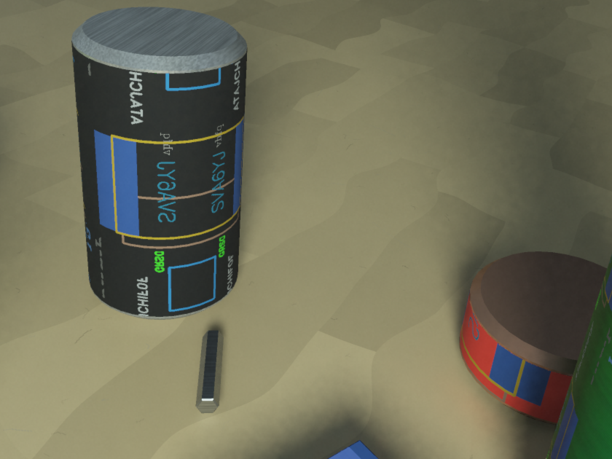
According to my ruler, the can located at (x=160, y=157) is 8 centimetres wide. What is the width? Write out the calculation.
Actual span ≈ 8.0 cm, as given
So the width is 8.0 cm.
